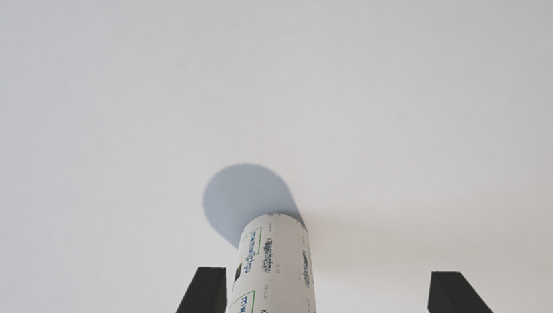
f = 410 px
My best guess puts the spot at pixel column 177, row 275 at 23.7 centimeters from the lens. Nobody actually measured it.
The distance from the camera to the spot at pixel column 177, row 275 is 33 centimeters.
